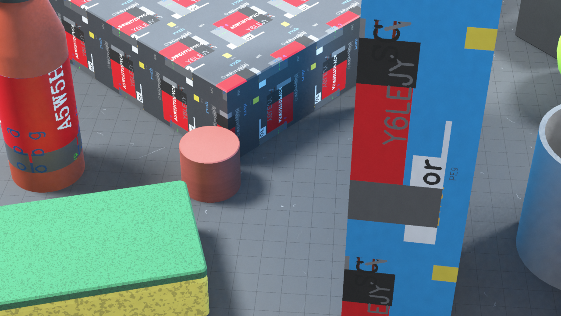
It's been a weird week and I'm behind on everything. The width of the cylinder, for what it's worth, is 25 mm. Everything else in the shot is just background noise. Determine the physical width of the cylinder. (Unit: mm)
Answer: 25 mm.
